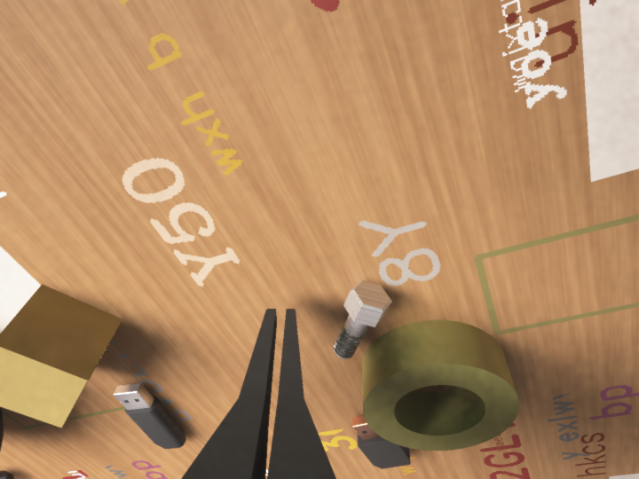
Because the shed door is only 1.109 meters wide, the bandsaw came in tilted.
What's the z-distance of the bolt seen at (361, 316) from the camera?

0.14 meters or so.

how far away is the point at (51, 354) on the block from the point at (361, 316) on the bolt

Straight line: 0.103 meters.

